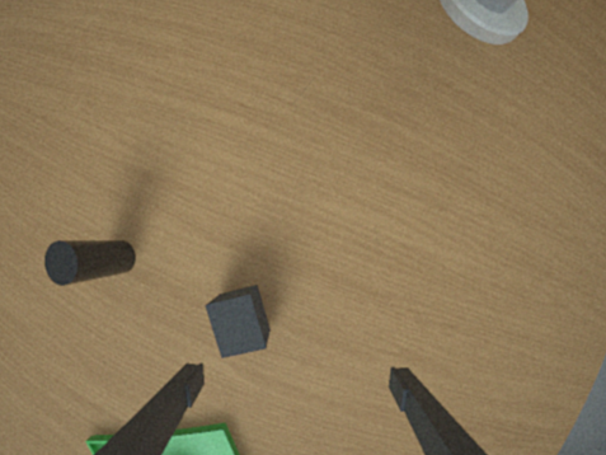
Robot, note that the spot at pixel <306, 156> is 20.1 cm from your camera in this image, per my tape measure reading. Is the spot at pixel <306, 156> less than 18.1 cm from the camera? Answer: no
